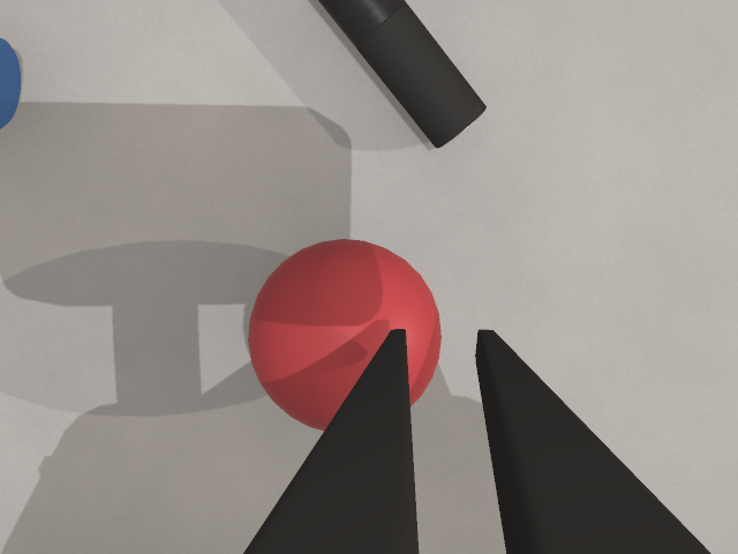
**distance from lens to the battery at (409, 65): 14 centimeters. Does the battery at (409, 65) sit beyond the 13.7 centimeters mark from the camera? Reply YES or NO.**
YES

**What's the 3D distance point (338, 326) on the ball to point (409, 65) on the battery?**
around 6.1 centimeters

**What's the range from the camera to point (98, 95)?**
around 14.6 centimeters

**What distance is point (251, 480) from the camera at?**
around 16.2 centimeters

